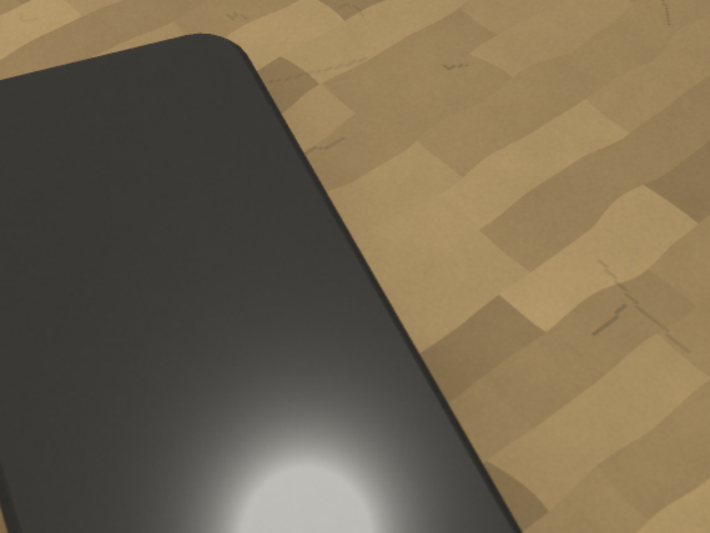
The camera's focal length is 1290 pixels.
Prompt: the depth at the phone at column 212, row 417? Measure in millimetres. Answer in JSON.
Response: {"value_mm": 199}

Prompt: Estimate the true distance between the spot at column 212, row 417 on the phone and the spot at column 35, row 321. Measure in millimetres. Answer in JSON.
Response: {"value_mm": 35}

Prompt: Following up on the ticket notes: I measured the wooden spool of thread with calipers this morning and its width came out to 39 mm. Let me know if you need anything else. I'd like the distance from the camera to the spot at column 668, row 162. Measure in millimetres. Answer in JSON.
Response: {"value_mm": 254}

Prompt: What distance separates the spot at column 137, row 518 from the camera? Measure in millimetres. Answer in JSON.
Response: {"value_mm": 187}

